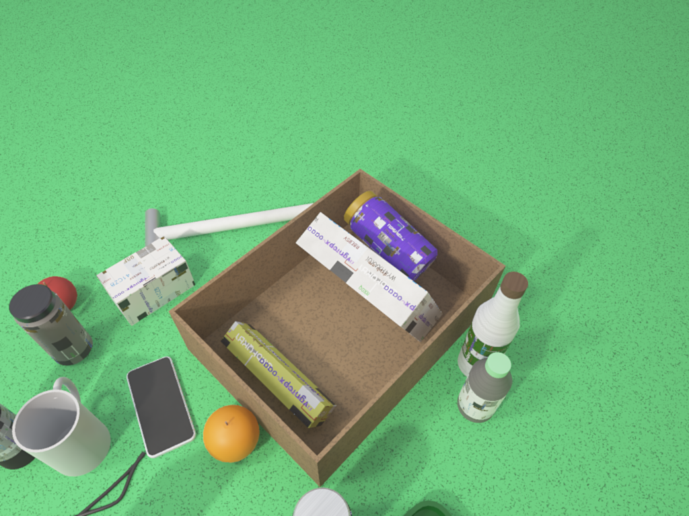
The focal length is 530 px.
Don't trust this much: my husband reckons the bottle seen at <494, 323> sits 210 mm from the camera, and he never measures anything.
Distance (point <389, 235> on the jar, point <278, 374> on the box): 264 mm
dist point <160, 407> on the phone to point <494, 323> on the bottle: 495 mm
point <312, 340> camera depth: 853 mm
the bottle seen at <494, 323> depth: 697 mm
